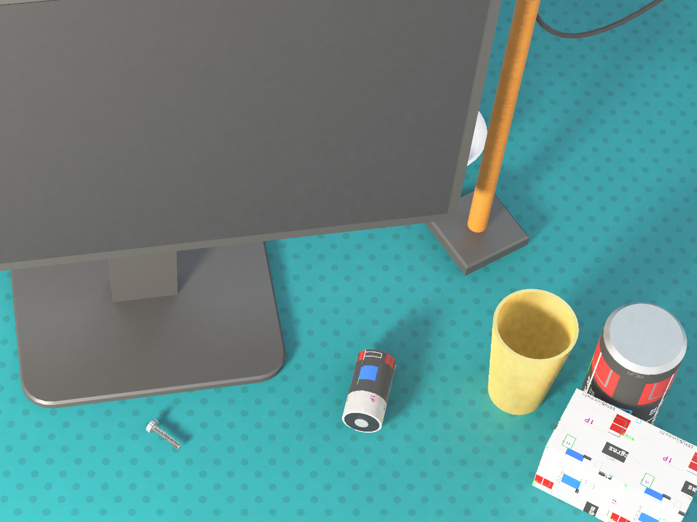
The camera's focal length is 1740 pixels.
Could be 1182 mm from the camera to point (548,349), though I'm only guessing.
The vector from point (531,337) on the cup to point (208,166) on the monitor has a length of 314 mm.
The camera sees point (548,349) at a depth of 1439 mm.
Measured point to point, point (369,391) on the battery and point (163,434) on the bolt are 170 mm apart.
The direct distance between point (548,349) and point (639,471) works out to 139 mm.
